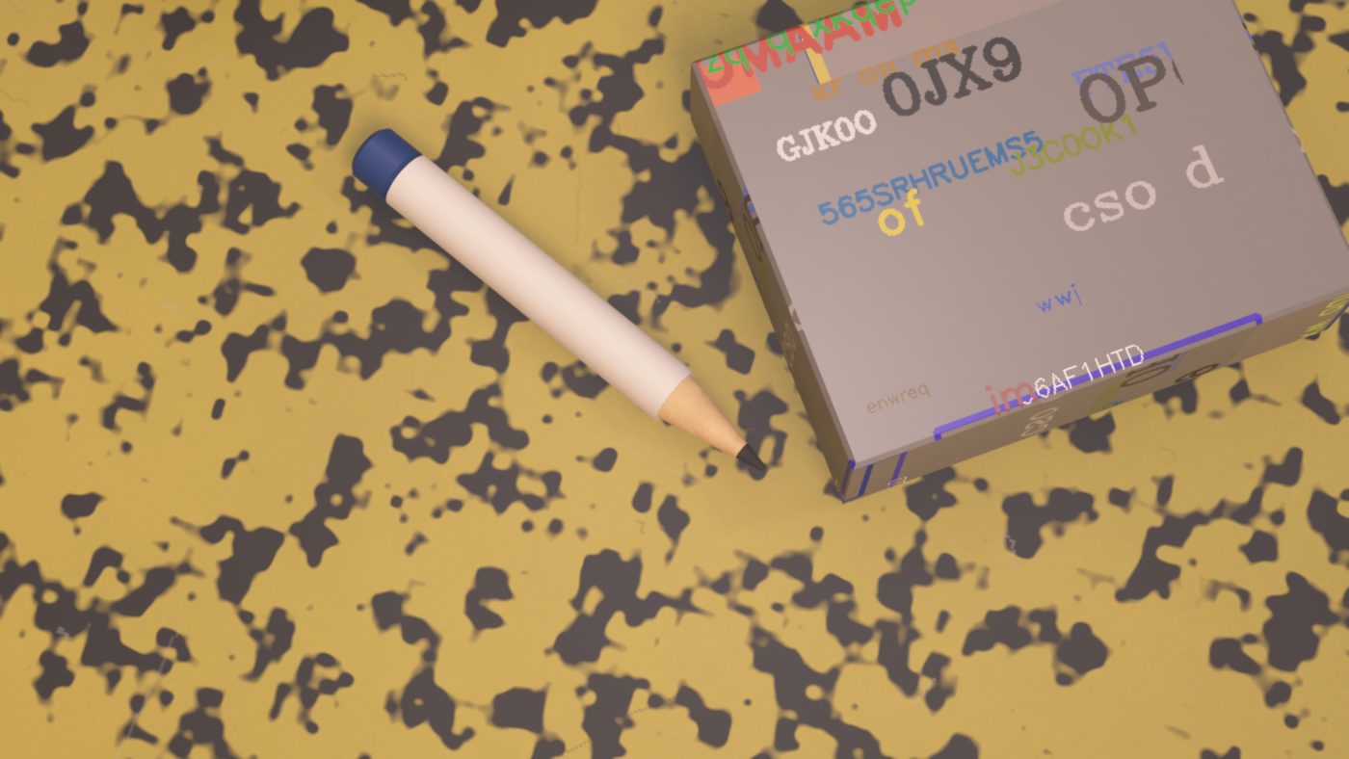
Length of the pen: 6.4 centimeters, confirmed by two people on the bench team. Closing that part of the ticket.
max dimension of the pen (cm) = 6.4
